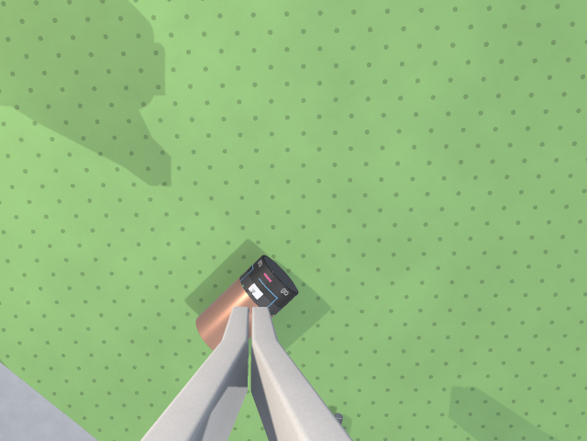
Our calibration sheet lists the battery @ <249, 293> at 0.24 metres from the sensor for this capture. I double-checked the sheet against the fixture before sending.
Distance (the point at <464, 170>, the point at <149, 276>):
0.221 metres
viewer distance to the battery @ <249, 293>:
0.24 metres
